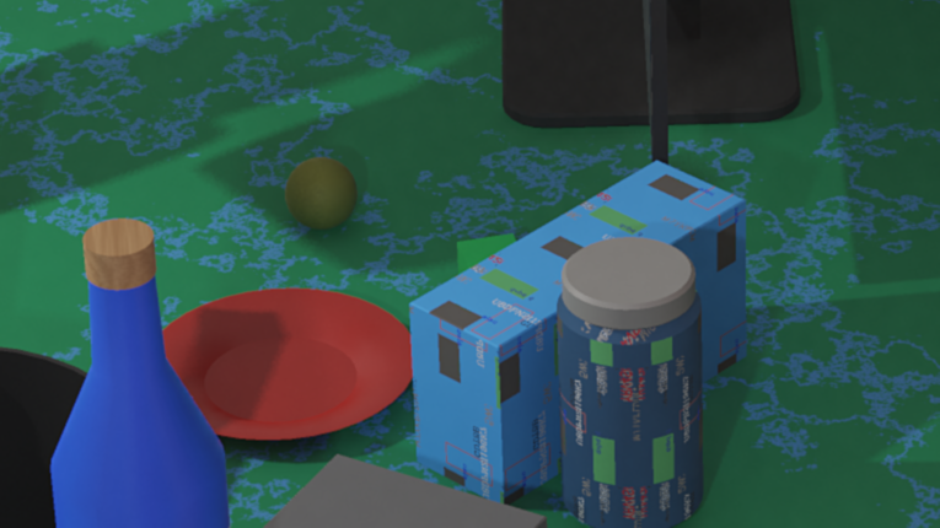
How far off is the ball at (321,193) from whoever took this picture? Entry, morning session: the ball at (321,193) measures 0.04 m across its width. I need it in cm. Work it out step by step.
Physical span = 4.0 cm (your figure)
Edges: (296, 218), (345, 169)
Apparent span = sqrt((345 - 296)**2 + (218 - 169)**2) = 69 px
Focal length ~ 4510 px
Depth = focal length * physical span / apparent span = 4510 * 4.0 / 69 = 261.4 cm
